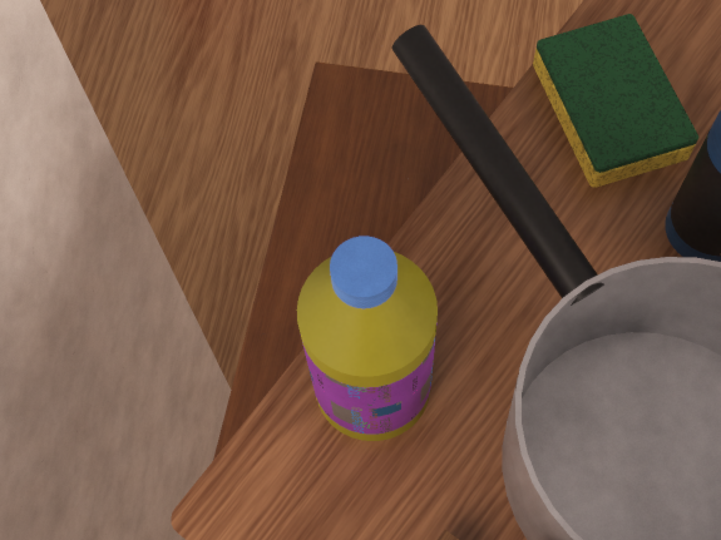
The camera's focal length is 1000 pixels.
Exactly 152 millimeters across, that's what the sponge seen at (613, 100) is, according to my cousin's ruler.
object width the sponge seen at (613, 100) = 152 millimeters
